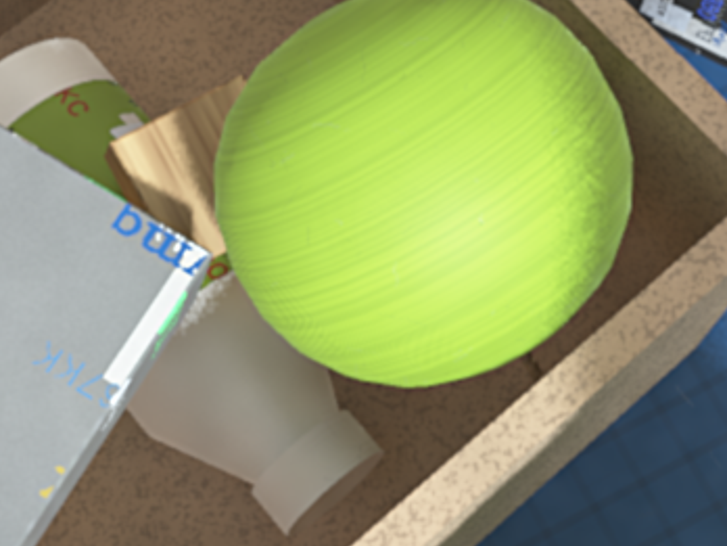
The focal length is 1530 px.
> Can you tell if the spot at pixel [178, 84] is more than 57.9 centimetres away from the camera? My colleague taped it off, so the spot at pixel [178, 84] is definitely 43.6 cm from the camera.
no
